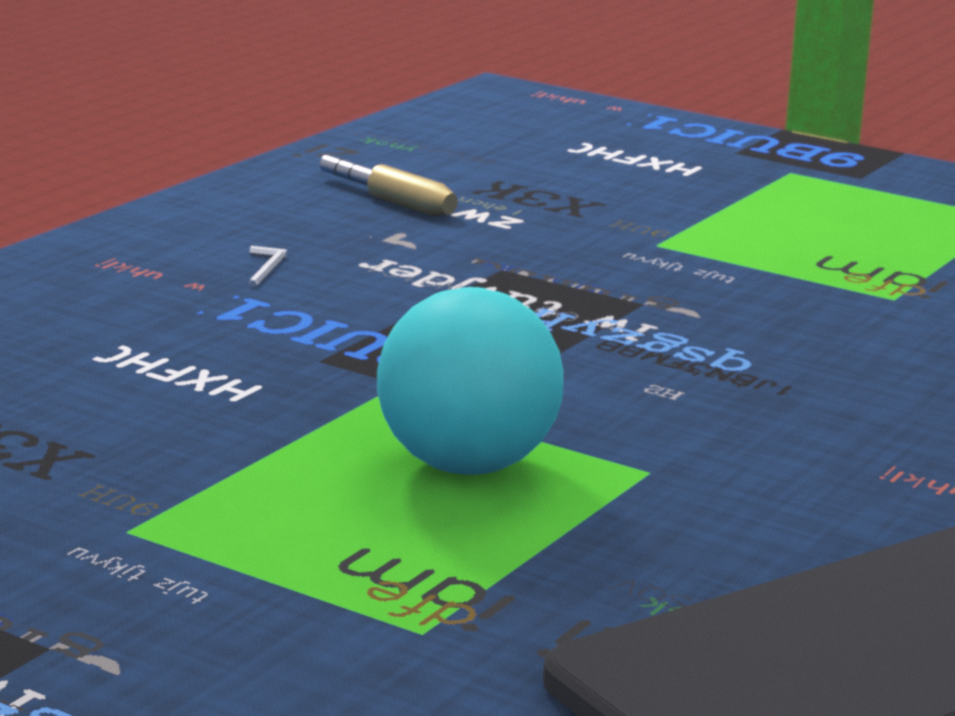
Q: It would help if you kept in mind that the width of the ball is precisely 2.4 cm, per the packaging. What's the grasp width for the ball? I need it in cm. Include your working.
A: Physical size = 2.4 cm (your figure)
So the width is 2.4 cm.
